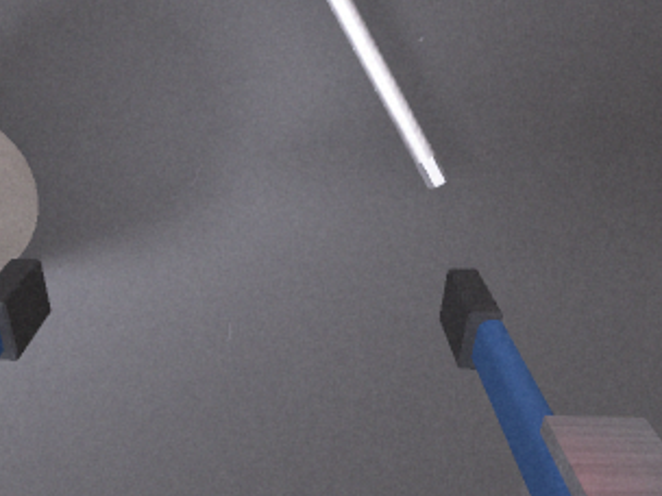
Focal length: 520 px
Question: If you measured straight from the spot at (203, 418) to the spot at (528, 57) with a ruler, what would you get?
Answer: 18.1 centimeters

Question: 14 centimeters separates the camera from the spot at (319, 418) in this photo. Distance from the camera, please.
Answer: 14 centimeters

